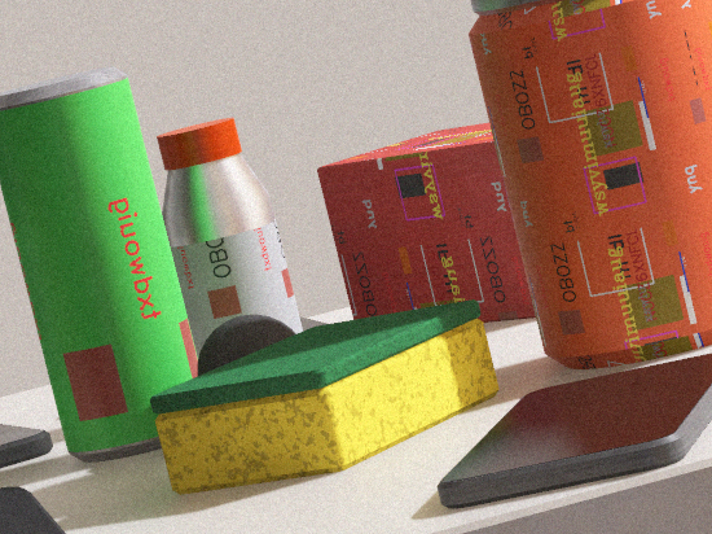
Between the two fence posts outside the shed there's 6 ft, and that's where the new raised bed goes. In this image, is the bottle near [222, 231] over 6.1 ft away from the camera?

No

